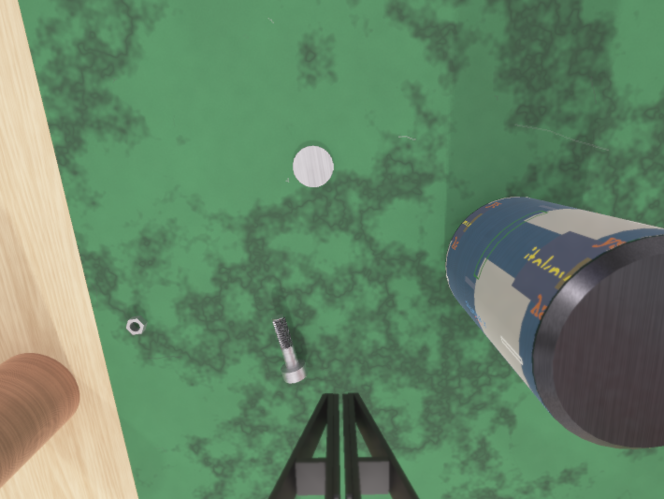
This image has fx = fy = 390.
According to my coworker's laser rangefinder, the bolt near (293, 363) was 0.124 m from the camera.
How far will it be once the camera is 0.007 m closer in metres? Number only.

0.117

